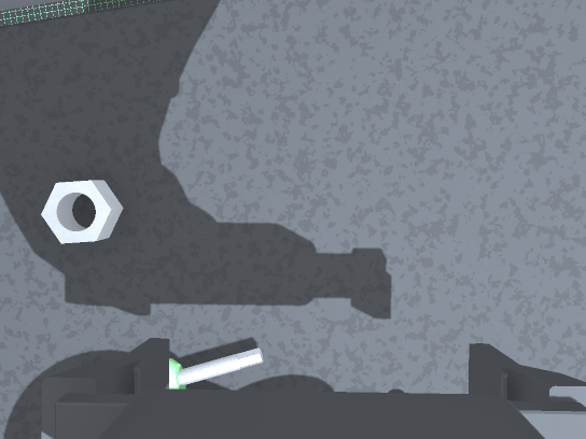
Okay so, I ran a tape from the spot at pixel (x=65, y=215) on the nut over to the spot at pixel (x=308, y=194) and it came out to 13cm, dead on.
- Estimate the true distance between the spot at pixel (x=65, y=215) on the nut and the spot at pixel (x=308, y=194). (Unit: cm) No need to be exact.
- 13cm
